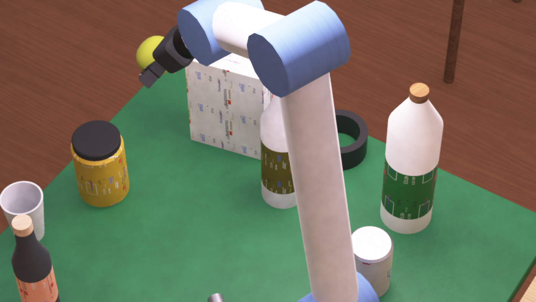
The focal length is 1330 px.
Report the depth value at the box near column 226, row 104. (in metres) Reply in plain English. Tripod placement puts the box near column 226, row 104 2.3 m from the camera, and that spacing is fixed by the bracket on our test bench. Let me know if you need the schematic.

You said it's 2.3 m.

